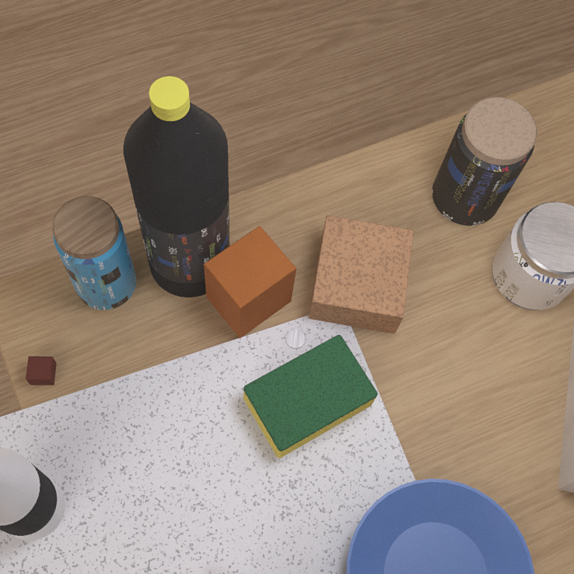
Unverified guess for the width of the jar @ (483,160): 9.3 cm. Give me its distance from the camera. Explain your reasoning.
Actual size ~ 7.5 cm
Opposite edges: (450, 144), (516, 177)
Size in the image = sqrt((516 - 450)**2 + (177 - 144)**2) = 74 px
Focal length ~ 860 px
Depth = focal length * actual size / size in the image = 860 * 7.5 / 74 = 87.2 cm
